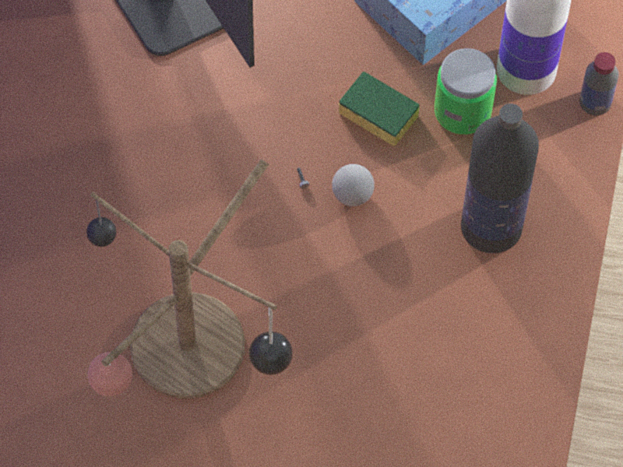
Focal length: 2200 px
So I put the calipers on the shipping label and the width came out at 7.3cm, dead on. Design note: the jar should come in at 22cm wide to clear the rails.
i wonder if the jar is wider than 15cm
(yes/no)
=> No
